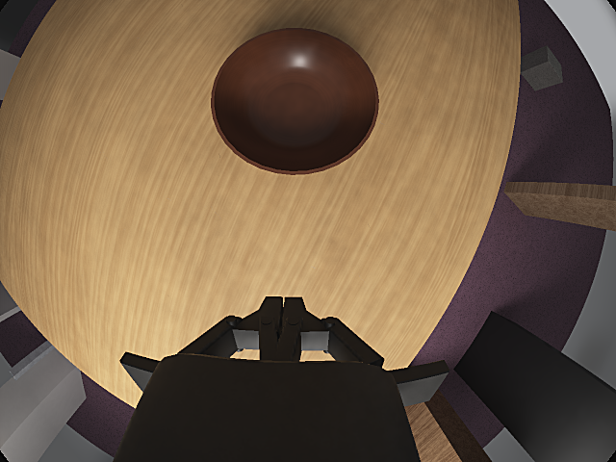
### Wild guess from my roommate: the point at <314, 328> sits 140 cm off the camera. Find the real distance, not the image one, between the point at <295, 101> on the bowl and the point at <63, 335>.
53.9 cm

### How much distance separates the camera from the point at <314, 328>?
9 cm

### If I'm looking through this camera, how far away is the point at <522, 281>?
130 cm

